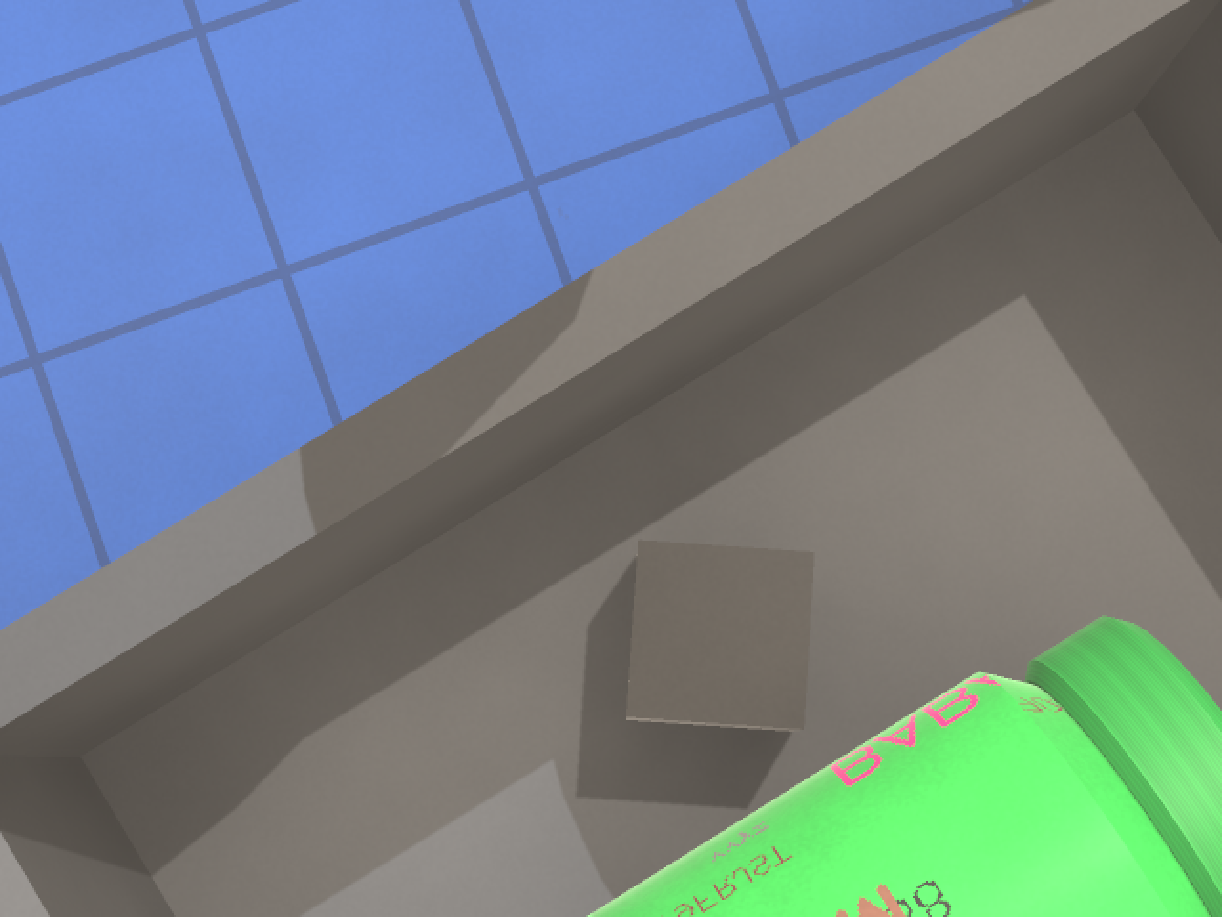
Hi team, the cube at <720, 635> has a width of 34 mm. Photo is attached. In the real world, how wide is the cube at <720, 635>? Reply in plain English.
34 mm

